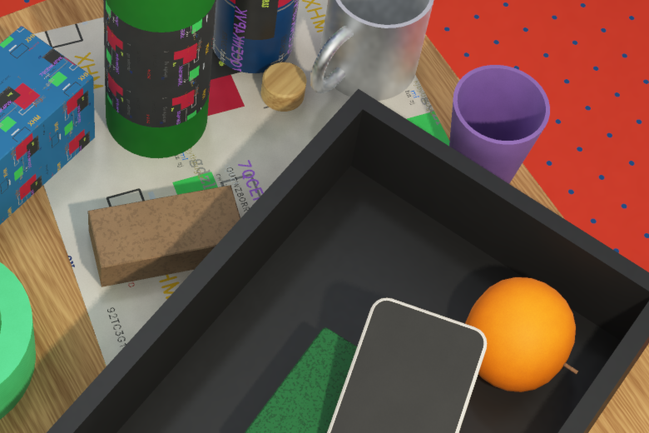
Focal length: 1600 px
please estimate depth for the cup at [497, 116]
About 1.173 m.
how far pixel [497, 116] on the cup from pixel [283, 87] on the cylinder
About 0.161 m.
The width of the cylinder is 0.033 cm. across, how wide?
I think there's been a mix-up: it looks like 0.033 m, not 0.033 cm.
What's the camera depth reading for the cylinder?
About 1.194 m.
